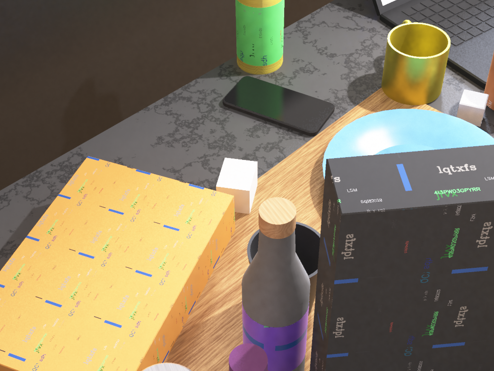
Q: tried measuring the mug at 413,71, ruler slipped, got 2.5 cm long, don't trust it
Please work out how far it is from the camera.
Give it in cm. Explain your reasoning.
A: Actual span ≈ 11.1 cm
Edge pixels: (406, 104), (422, 23)
Apparent span = √((422 - 406)² + (104 - 23)²) = 83 px
Focal length ≈ 820 px
Depth = focal length · actual span / apparent span = 820 · 11.1 / 83 = 109.7 cm
